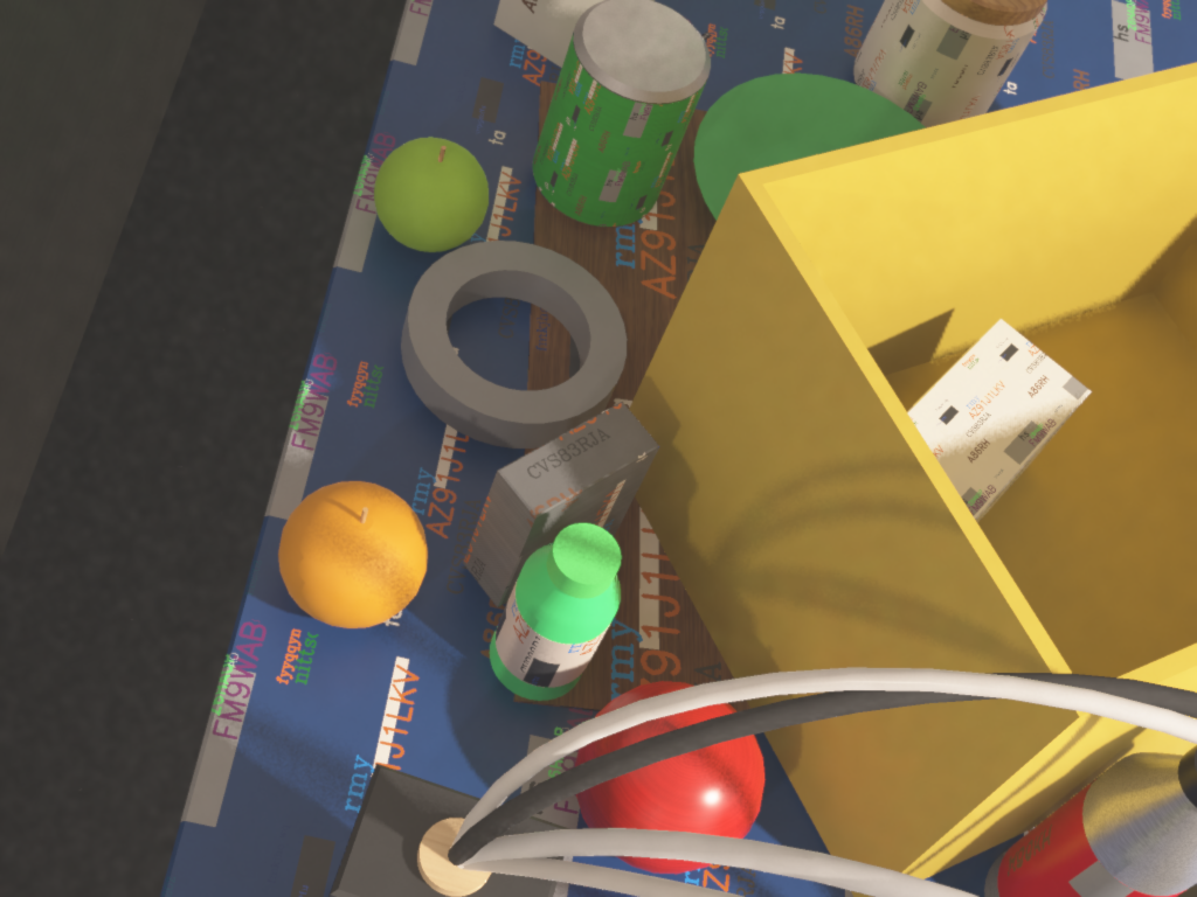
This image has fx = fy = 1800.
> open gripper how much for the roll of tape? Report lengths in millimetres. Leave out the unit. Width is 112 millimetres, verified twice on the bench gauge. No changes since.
112
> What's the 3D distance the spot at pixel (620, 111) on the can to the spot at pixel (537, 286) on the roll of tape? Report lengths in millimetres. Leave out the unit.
102
